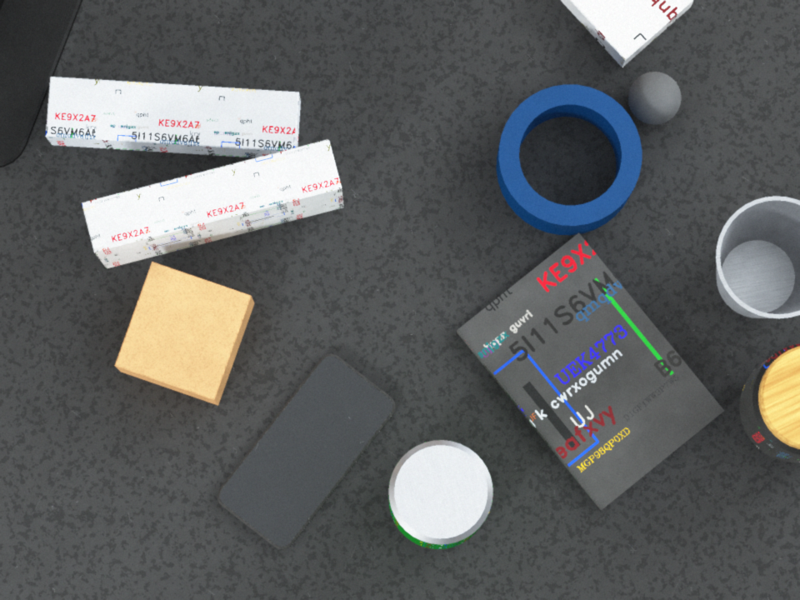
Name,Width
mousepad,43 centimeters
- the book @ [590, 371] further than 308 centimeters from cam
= no
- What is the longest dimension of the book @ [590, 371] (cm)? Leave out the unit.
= 17
